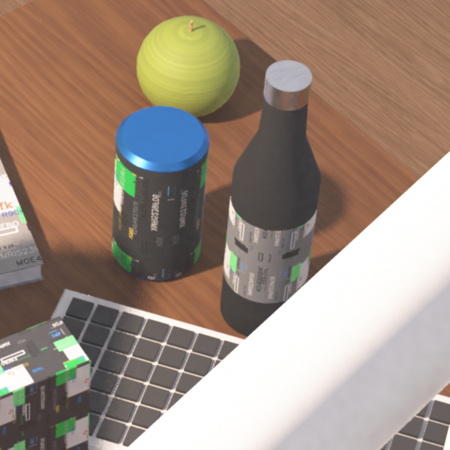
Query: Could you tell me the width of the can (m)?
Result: 0.06
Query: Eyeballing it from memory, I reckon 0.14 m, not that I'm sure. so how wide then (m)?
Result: 0.06
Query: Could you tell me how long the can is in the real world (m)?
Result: 0.13
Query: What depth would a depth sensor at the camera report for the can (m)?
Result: 1.45
